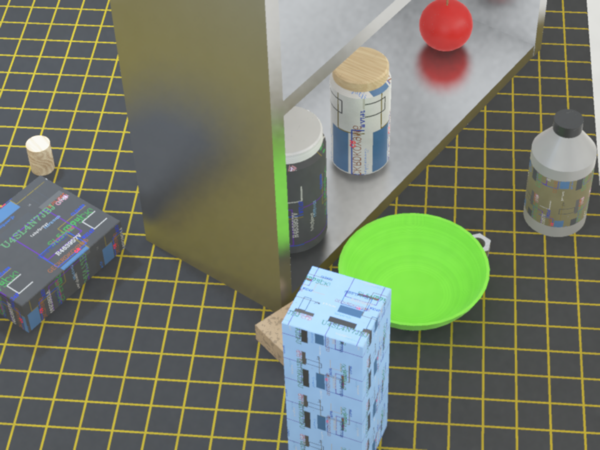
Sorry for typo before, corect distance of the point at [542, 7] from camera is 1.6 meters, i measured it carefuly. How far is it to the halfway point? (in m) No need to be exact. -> 0.8 meters
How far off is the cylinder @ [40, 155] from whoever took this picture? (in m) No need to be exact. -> 1.5 meters
